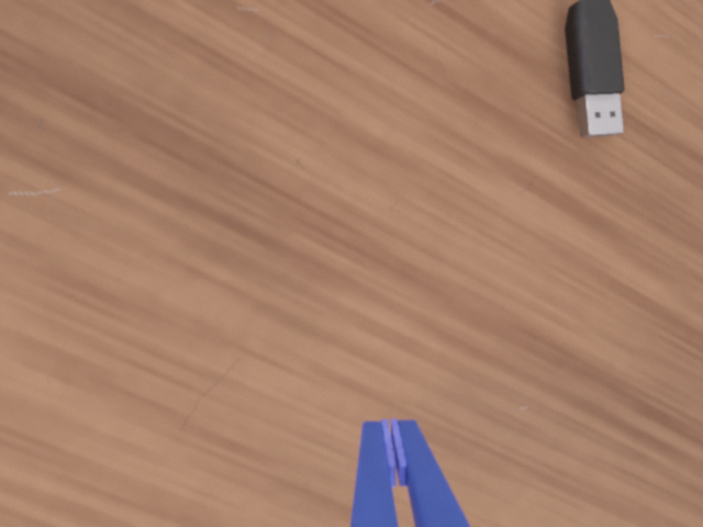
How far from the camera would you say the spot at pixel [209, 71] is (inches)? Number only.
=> 5.5
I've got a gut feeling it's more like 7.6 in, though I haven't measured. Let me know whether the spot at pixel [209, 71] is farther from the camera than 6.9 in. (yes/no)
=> No.
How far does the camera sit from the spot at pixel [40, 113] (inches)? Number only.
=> 5.1
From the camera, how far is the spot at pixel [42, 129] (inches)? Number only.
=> 5.1
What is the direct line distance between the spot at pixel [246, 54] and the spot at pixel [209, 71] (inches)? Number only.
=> 0.4
